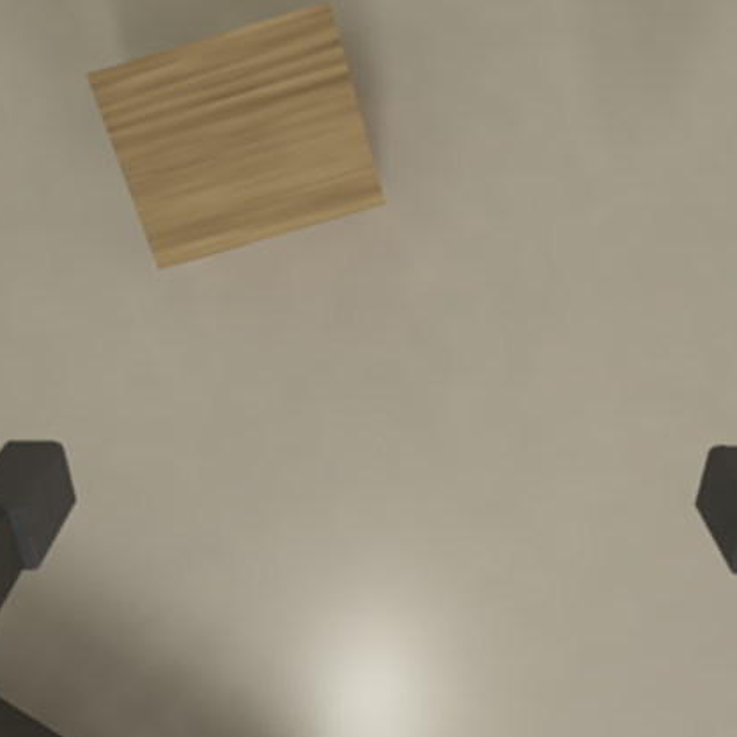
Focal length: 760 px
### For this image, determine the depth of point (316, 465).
Somewhere near 18.8 cm.

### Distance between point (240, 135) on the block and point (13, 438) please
Around 9.7 cm.

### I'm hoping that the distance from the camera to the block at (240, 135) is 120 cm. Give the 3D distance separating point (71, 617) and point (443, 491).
10.2 cm or so.

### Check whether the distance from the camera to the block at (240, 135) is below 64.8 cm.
yes

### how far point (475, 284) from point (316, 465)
That's roughly 5.9 cm.

